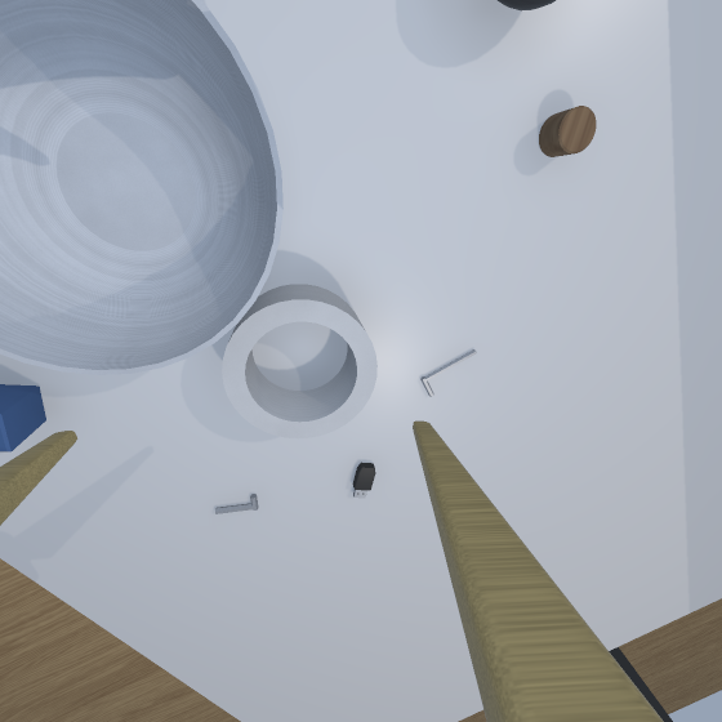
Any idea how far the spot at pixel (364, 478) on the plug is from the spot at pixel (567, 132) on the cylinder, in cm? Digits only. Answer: 31.3
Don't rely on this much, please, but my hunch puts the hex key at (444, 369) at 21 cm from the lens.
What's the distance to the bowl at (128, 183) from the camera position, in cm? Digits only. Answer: 22.6
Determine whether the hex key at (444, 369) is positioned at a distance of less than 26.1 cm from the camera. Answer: No.
